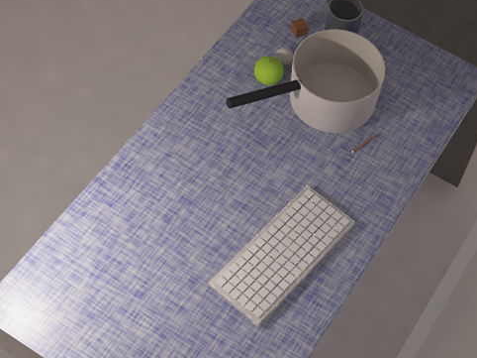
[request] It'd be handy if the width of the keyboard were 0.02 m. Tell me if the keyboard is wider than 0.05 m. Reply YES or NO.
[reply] YES.
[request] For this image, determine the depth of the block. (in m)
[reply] Depth: 2.23 m.
